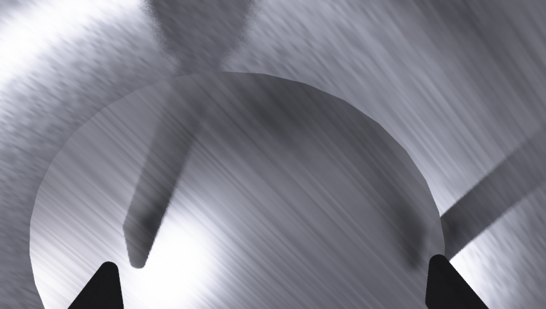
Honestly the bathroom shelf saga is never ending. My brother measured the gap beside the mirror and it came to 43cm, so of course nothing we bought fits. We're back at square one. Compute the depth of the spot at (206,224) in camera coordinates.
9.4cm.
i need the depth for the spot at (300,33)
7.5cm.
